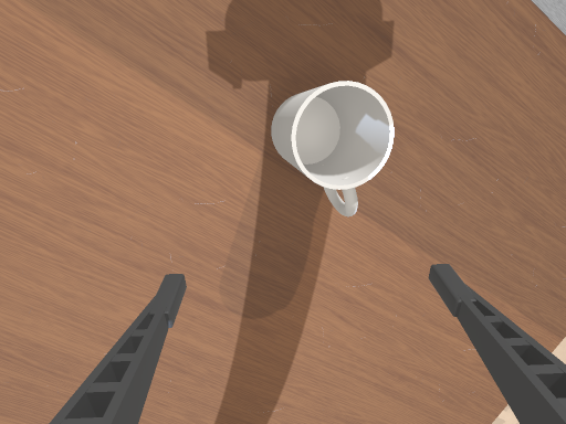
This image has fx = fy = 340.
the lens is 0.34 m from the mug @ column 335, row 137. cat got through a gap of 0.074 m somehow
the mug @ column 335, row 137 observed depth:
0.34 m.
